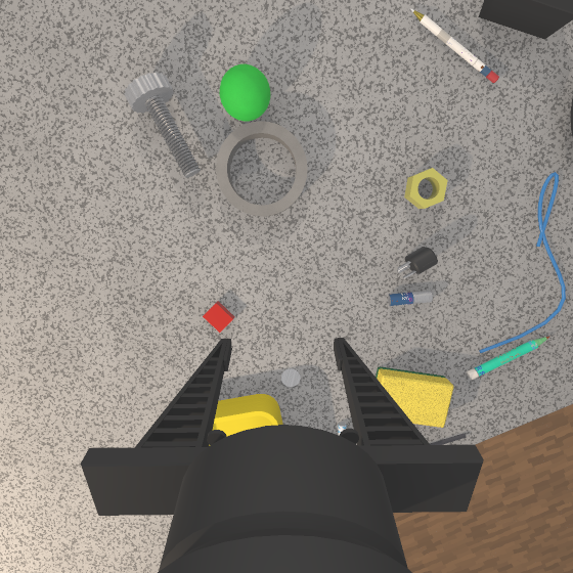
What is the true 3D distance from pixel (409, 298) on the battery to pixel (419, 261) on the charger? 2 inches.
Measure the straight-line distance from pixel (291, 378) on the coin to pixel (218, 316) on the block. 4.8 inches.
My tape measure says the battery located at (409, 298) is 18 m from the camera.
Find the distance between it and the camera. That 18 m doesn't fit this picture. I'd estimate 17.5 inches.
